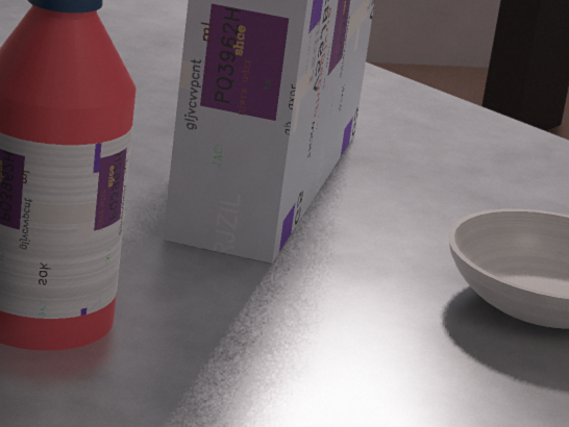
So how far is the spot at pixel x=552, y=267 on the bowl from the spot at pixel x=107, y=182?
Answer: Approx. 0.254 meters.
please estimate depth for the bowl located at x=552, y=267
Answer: Approx. 0.813 meters.
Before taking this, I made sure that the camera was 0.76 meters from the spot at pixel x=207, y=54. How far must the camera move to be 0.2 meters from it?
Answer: 0.56 meters.
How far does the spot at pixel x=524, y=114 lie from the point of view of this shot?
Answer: Approx. 3.675 meters.
